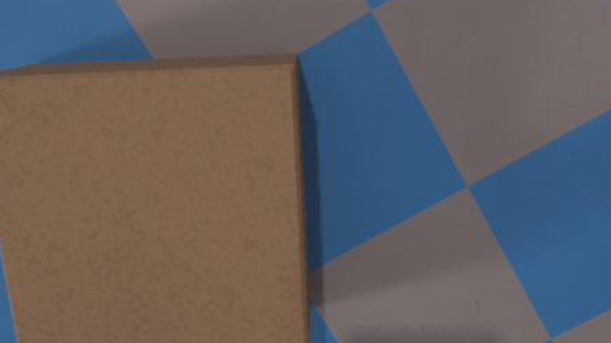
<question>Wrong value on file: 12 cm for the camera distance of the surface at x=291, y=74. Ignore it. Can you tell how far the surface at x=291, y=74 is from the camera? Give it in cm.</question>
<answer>10.5 cm</answer>
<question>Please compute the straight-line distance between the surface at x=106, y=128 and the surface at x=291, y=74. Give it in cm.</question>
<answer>3.4 cm</answer>
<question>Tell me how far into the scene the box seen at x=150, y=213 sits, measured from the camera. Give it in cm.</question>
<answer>11.2 cm</answer>
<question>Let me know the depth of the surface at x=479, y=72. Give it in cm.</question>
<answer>12.9 cm</answer>
